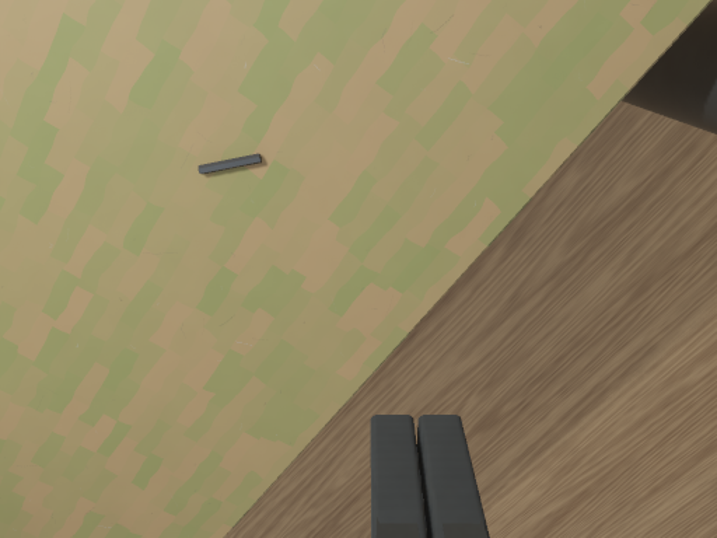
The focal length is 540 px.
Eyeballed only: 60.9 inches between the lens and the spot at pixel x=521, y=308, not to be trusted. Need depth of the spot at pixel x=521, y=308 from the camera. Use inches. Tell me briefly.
46.7 inches or so.

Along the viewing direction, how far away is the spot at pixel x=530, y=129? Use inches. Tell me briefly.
I'd say 11.6 inches.

